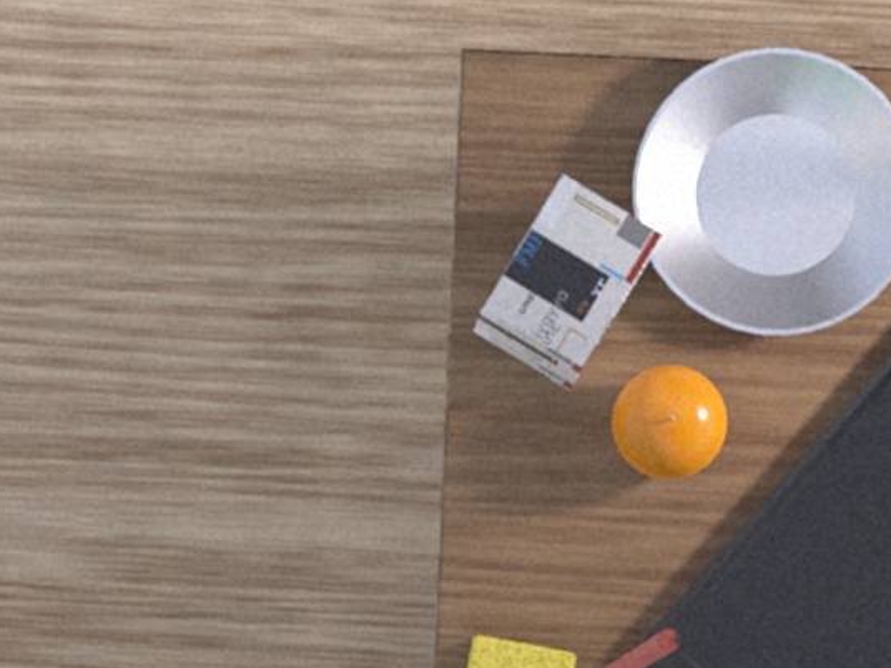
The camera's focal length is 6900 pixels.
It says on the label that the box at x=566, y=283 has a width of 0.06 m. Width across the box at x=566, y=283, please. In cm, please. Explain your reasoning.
Physical size = 6.0 cm, as given
Answer: 6.0 cm
